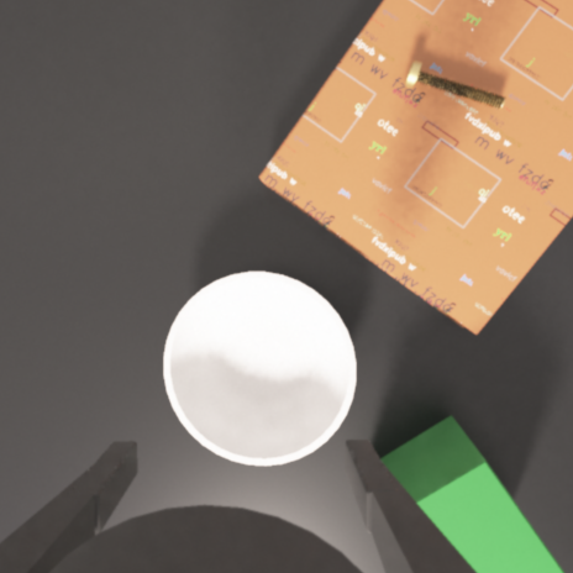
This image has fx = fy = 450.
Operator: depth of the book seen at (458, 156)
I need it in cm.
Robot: 20.9 cm
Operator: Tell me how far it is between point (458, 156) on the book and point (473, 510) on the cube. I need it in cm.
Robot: 15.4 cm
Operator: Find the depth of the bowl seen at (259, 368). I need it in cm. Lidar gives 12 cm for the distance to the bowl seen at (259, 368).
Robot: 12 cm
